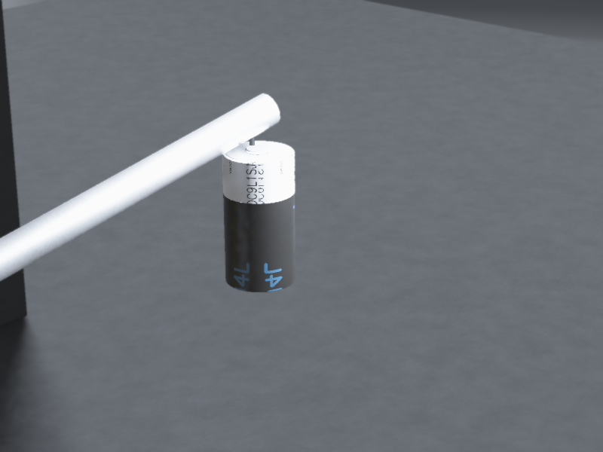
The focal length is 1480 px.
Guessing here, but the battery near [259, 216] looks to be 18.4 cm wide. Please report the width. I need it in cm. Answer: About 2.5 cm.
